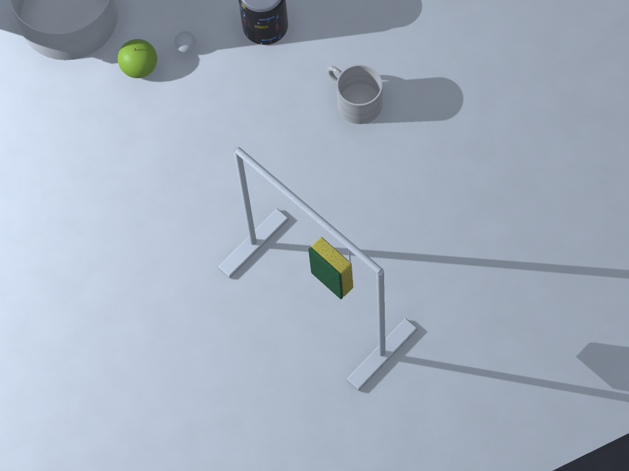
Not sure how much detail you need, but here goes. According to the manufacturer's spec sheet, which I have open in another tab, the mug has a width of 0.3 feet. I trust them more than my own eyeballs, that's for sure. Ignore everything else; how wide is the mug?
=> 0.3 feet, going by the figure you gave.
